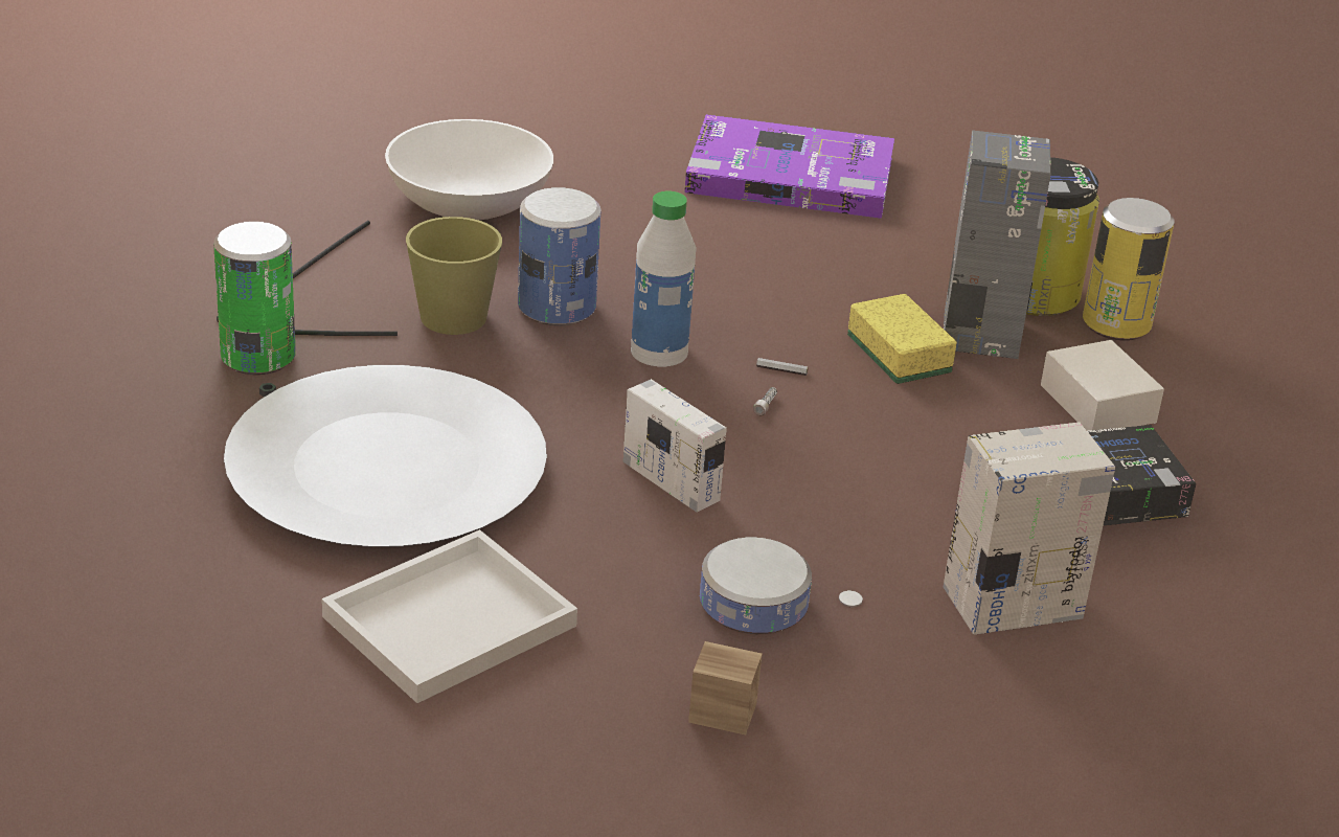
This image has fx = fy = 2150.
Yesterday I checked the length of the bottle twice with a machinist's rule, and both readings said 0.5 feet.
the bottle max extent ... 0.5 feet
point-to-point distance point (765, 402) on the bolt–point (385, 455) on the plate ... 1 foot
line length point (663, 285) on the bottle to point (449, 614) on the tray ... 1.3 feet
